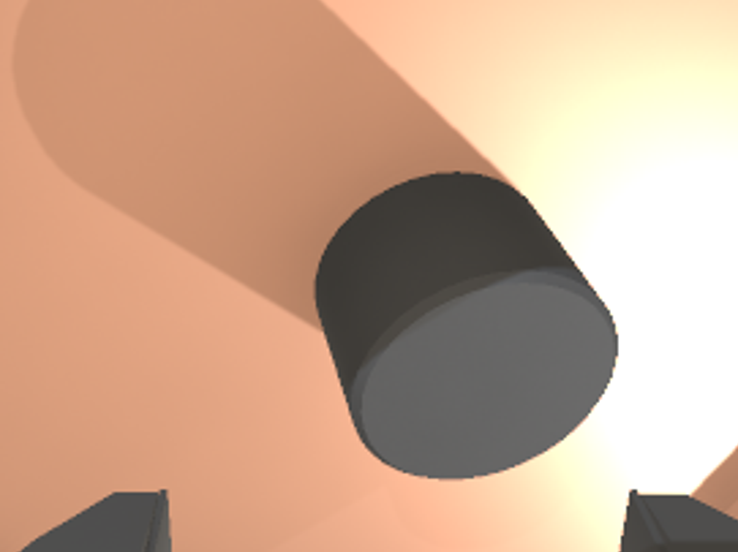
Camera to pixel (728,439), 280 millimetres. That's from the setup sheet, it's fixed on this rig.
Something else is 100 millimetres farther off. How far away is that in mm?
380 millimetres.
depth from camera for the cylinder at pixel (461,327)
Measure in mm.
172 millimetres.
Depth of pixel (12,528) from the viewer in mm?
231 millimetres.
